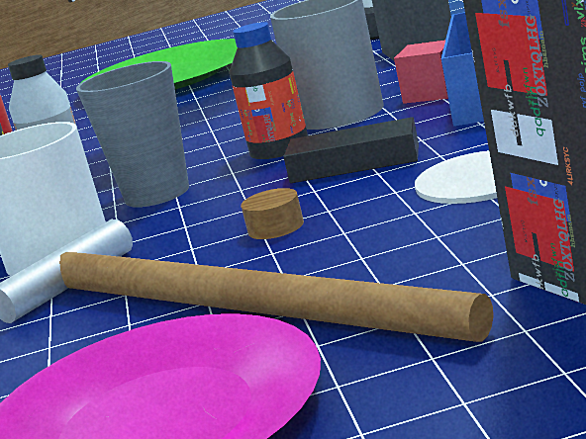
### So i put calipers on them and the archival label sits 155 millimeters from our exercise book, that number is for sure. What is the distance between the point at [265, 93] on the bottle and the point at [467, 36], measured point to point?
231 millimeters

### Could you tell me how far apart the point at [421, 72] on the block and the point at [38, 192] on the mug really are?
378 millimeters

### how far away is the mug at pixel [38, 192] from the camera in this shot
801 millimeters

